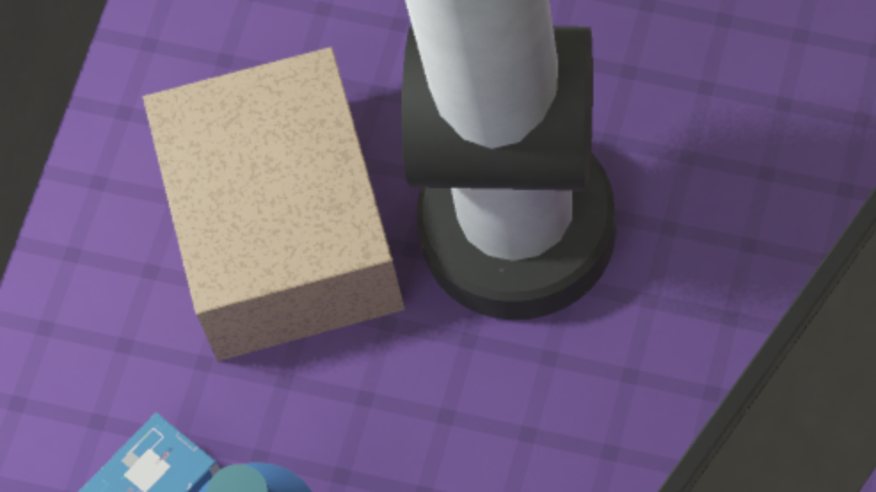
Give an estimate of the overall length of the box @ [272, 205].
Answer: roughly 0.16 meters
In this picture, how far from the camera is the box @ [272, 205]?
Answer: roughly 1.45 meters
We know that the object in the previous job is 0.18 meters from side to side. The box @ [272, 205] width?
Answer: roughly 0.11 meters
